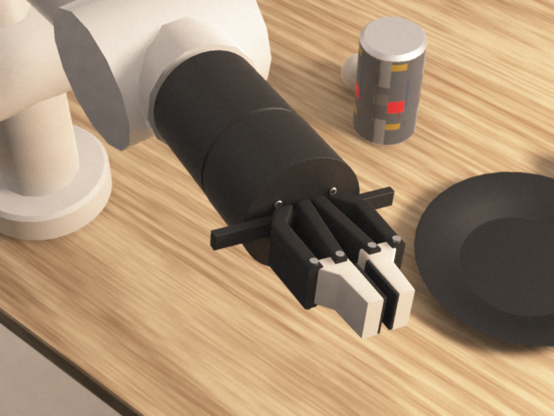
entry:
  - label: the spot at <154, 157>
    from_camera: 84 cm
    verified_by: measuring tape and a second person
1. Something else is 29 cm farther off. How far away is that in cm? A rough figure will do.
113 cm
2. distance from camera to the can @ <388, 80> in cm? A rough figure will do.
79 cm
